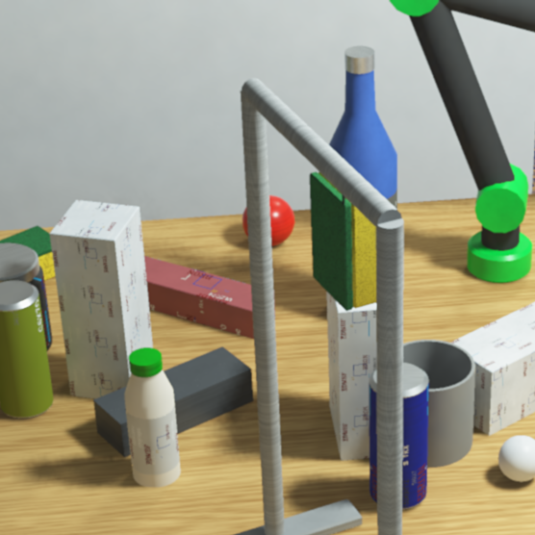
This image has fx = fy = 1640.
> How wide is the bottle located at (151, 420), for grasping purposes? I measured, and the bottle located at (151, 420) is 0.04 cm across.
About 0.04 m, going by the photo. Is 0.04 cm a typo?
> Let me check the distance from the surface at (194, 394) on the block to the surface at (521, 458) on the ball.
That's roughly 0.33 m.
